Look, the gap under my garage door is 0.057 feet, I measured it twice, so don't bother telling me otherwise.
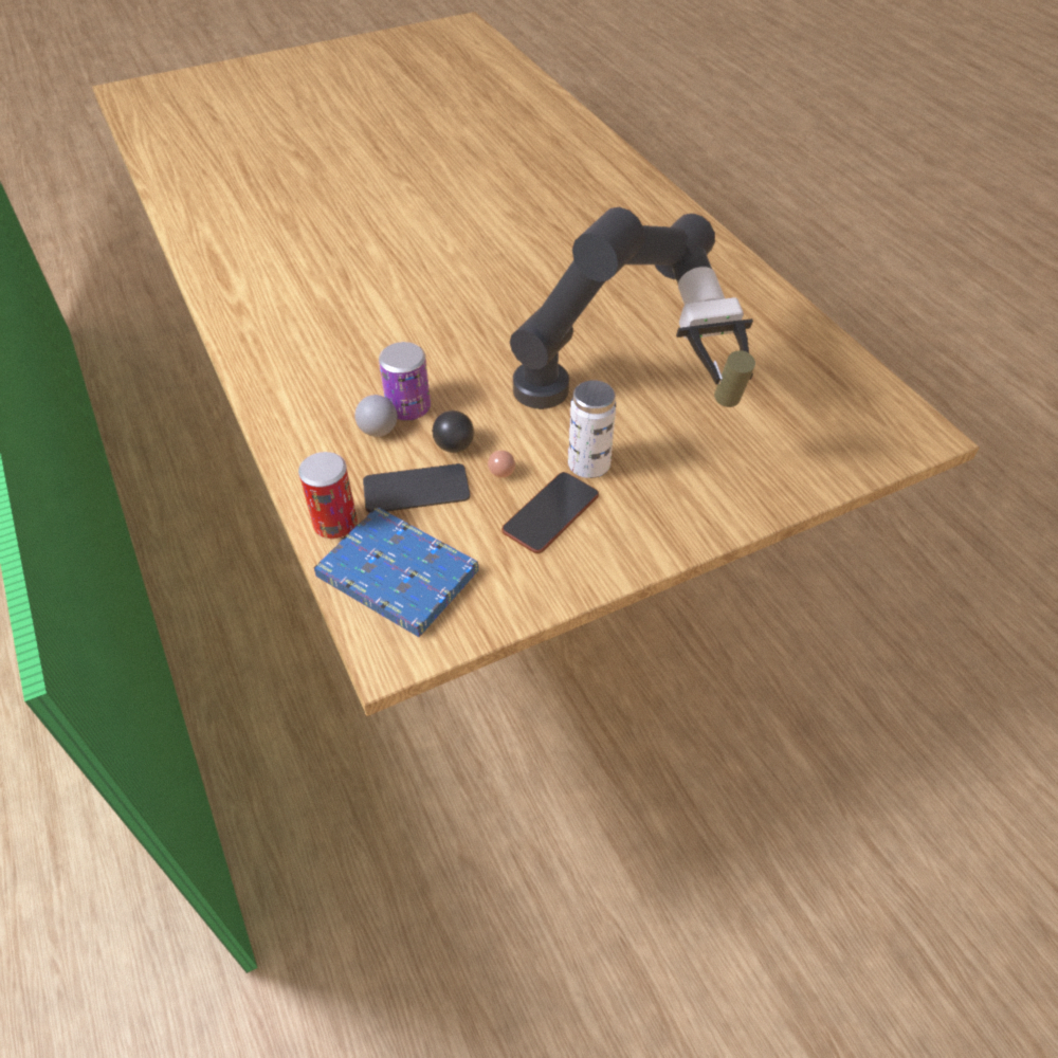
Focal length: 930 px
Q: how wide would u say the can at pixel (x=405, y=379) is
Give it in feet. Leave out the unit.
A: 0.2
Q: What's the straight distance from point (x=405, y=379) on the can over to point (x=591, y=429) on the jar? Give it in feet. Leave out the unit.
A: 1
